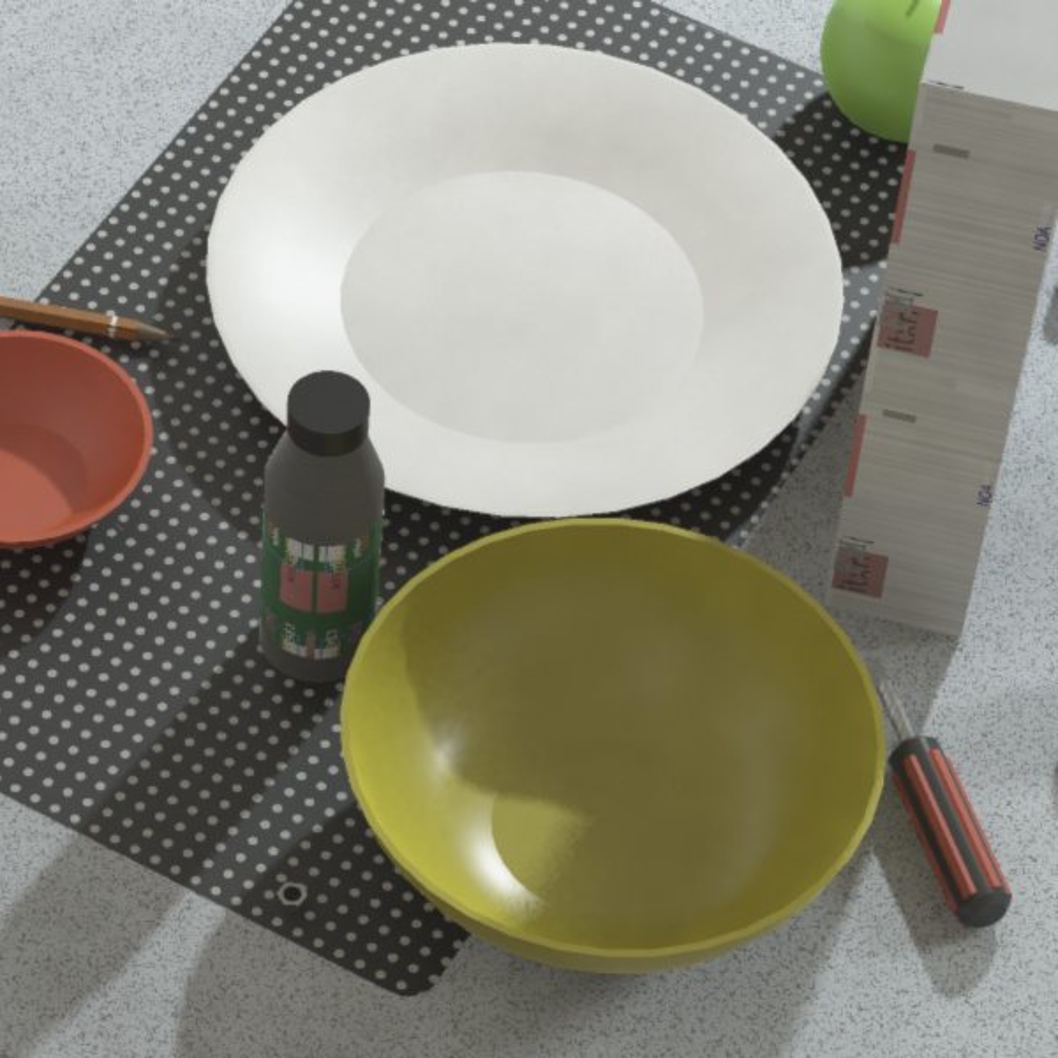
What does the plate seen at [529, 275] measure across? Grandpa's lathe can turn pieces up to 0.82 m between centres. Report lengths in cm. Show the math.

Distance ≈ 189.2 cm
Opposite edges: (207, 268), (841, 291)
Size in pixels = √((841 − 207)² + (291 − 268)²) = 634 px
Focal length ≈ 4740 px
True size = distance × size in pixels / focal length = 189.2 × 634 / 4740 = 25.3 cm
